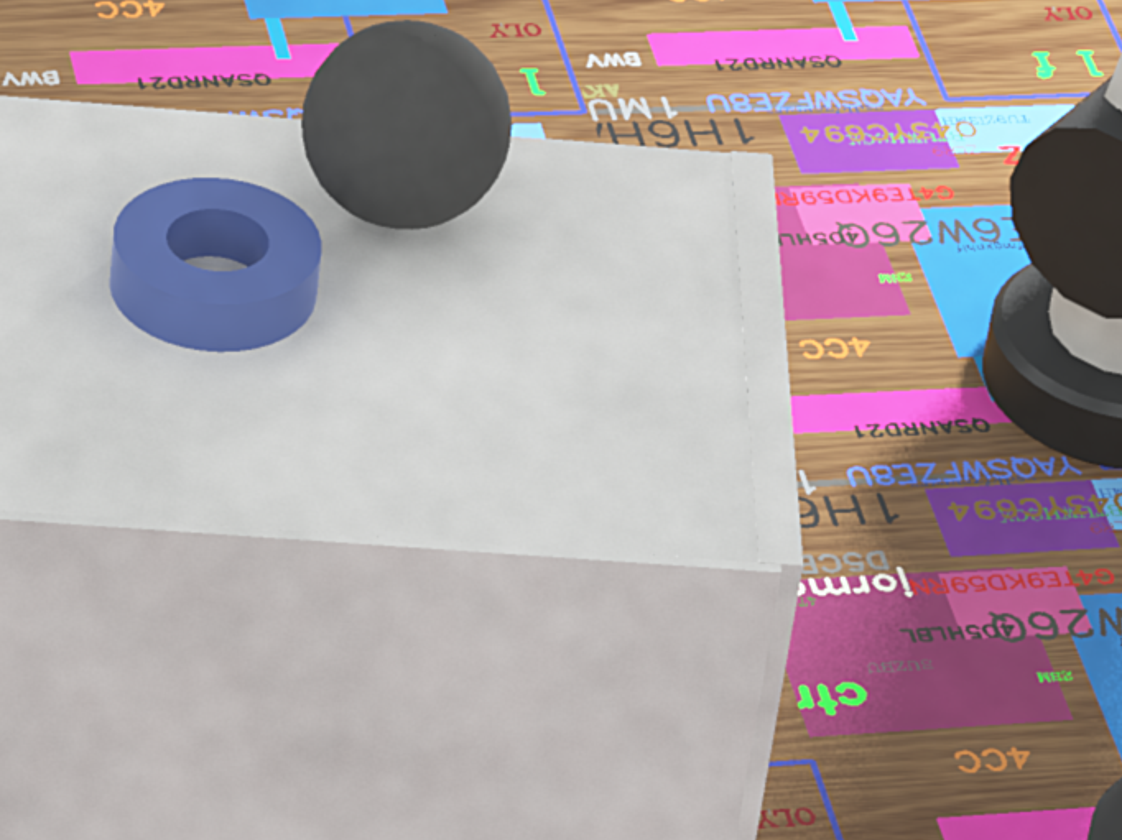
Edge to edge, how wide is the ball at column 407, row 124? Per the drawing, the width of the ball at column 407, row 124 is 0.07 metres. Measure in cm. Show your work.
Real span = 7.0 cm (as stated)
There's nothing to calculate: the width is 7.0 cm.
